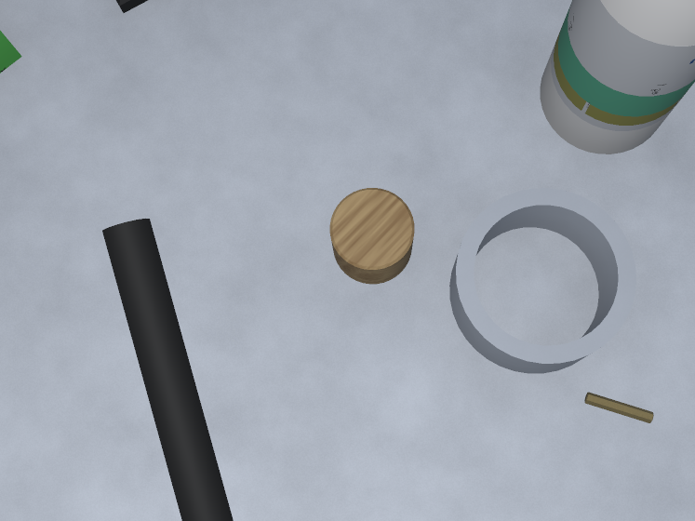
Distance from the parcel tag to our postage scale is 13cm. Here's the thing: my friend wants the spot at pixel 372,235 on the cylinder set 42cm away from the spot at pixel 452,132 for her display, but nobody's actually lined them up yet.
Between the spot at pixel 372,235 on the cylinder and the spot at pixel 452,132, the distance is 10cm.
